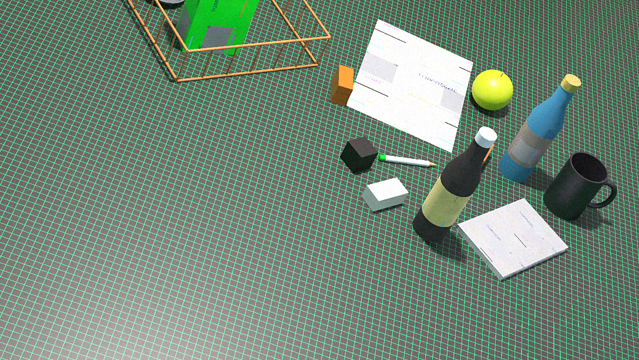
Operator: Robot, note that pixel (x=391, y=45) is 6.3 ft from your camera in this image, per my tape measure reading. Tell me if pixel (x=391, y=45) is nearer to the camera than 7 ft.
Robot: Yes
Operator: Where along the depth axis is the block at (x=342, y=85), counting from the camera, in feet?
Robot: 5.7 ft
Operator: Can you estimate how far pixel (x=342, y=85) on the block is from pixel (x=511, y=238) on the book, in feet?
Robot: 1.1 ft
